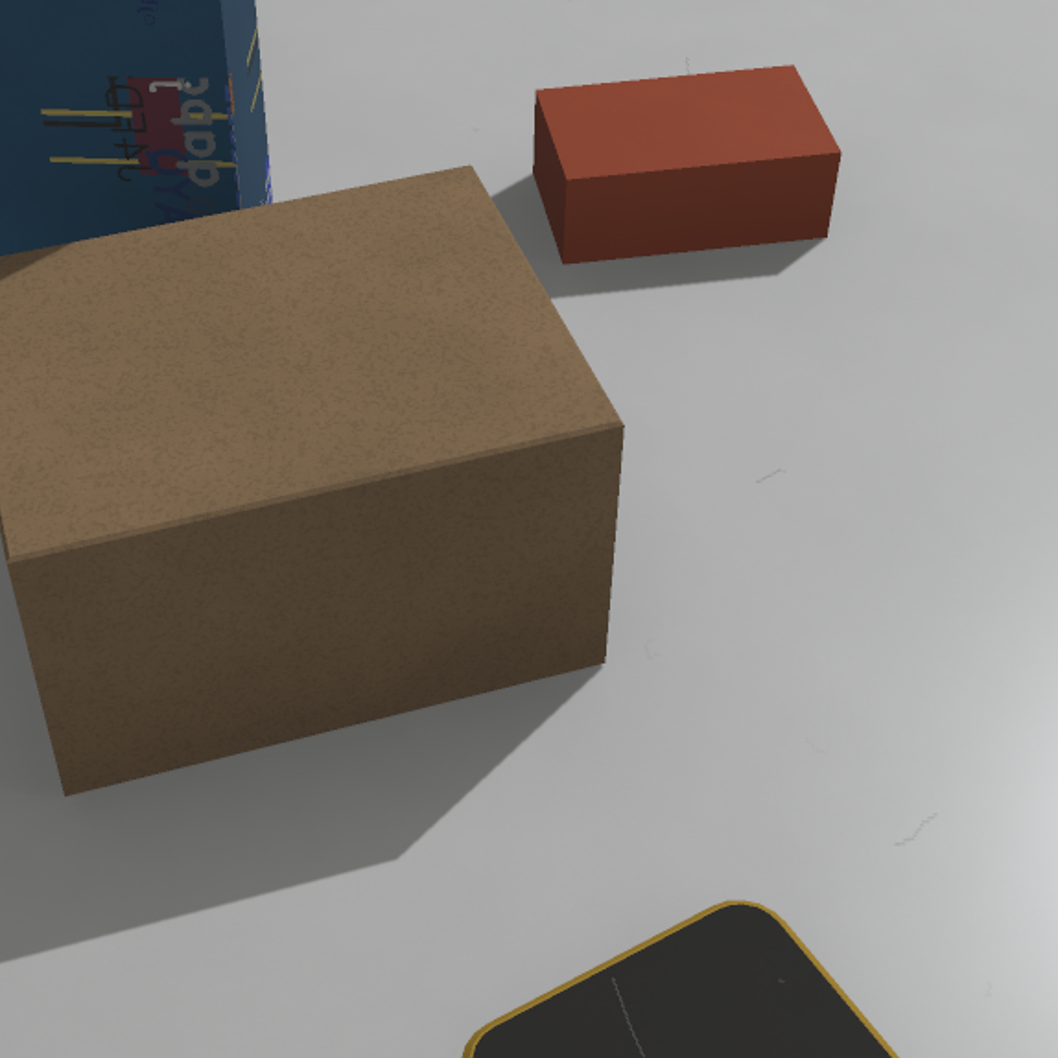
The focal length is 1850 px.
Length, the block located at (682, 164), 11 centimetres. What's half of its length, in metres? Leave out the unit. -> 0.055
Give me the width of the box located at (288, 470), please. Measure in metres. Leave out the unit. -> 0.157
